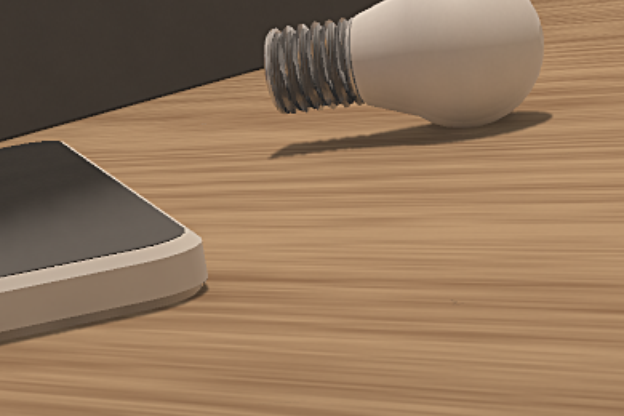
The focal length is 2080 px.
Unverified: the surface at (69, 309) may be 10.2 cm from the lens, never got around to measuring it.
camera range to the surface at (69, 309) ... 26.7 cm
